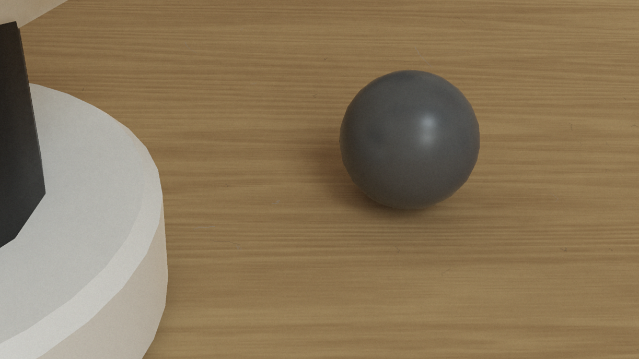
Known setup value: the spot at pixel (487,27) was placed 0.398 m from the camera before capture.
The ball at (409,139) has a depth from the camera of 0.235 m.
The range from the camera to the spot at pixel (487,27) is 0.398 m.
